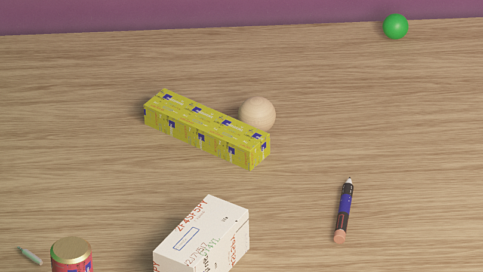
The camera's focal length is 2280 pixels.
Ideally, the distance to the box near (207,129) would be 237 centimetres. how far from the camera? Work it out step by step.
Real size: about 19.7 cm
Opposite edges: (146, 102), (267, 155)
Size in the image = sqrt((267 - 146)^2 + (155 - 102)^2) = 132 px
Depth = focal length * real size / size in the image = 2280 * 19.7 / 132 = 340.3 cm
